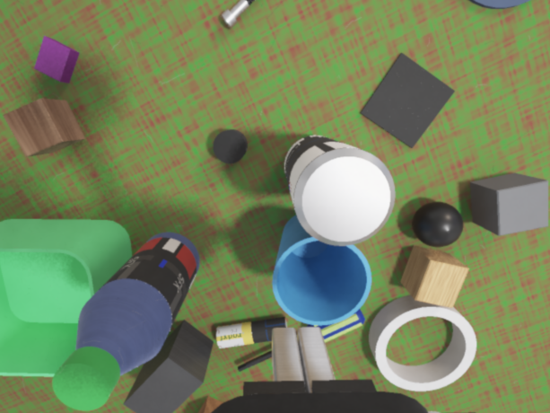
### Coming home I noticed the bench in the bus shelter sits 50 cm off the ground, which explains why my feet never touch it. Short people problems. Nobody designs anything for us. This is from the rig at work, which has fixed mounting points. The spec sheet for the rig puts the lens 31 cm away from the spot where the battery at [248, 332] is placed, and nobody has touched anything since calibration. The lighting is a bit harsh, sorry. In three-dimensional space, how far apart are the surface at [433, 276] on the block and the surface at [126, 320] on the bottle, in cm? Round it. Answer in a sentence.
It comes to 23 cm.

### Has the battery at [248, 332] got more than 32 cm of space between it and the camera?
no

